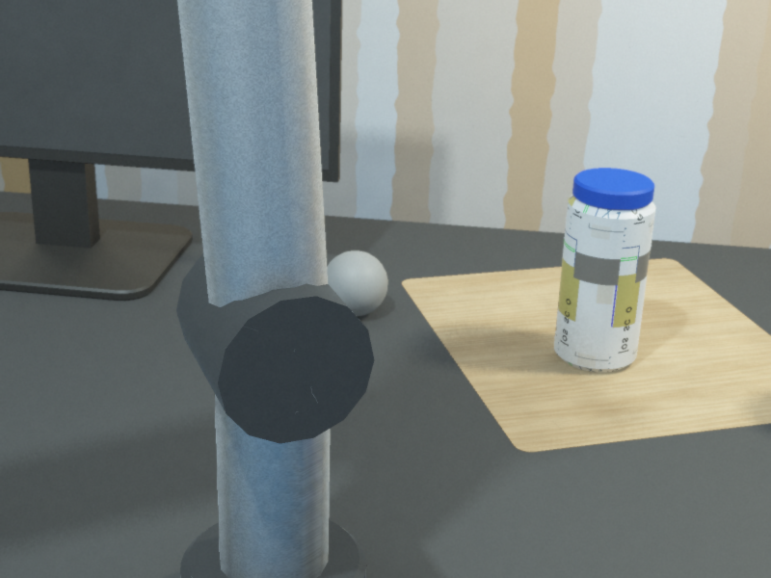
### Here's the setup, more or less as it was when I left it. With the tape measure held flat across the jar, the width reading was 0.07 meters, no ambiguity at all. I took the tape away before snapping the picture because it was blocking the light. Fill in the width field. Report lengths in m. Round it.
0.07 meters

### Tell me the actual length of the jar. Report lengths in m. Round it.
~0.17 meters

